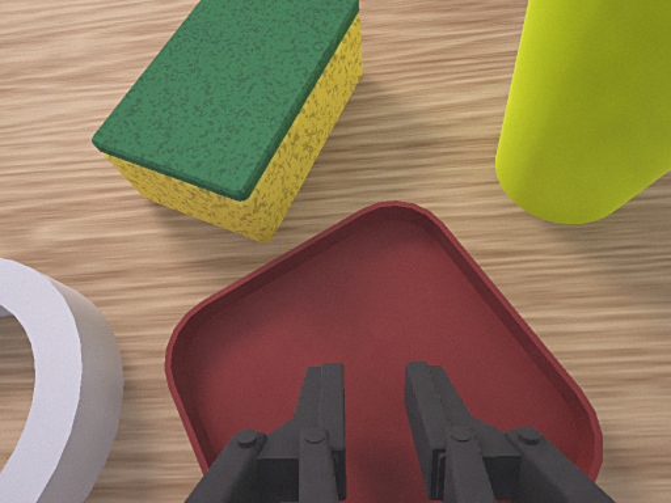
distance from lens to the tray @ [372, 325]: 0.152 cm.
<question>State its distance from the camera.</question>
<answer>Roughly 0.152 m. The 0.152 cm figure must have the wrong number or unit.</answer>
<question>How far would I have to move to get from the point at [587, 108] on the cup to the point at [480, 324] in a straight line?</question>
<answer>0.074 m.</answer>
